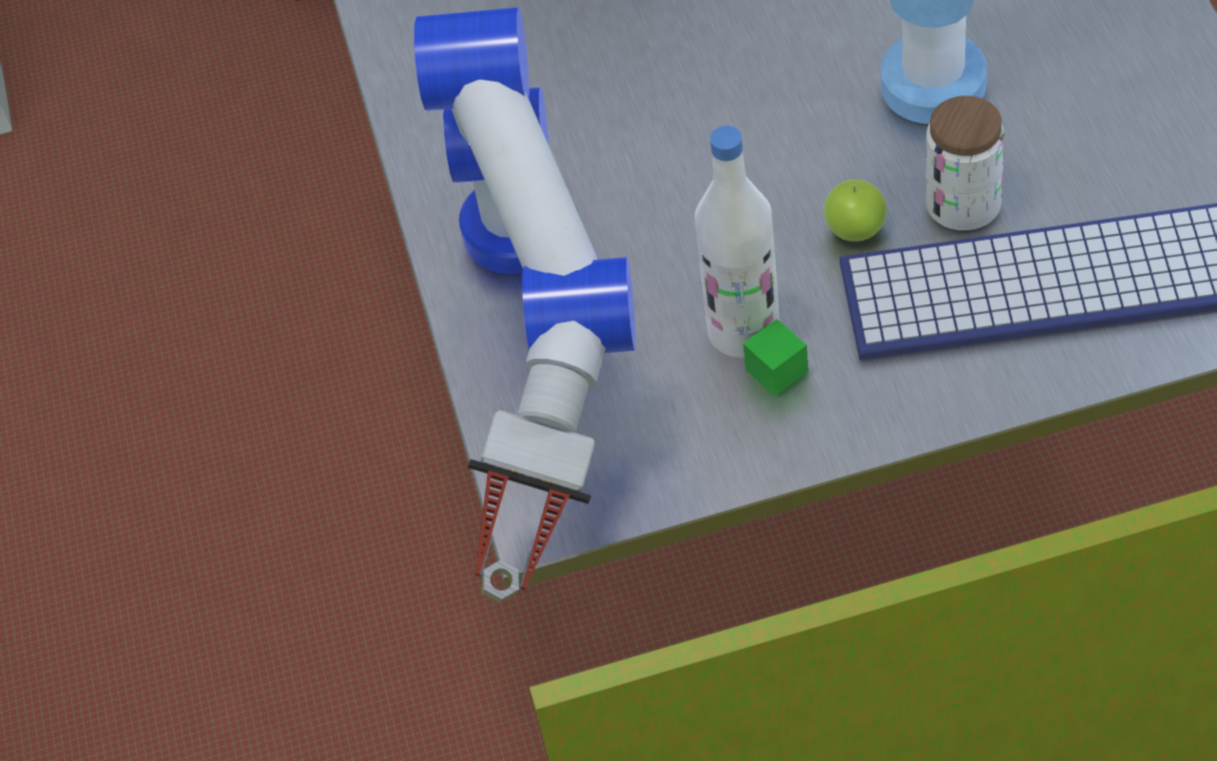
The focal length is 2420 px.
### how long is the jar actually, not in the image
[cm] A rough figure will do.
15cm.

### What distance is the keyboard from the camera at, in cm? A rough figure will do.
251cm.

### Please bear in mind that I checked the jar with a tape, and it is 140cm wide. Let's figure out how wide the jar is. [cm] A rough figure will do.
Roughly 8cm. The 140cm figure must have the wrong number or unit.

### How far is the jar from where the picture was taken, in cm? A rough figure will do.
248cm.

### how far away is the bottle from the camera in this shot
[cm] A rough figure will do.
237cm.

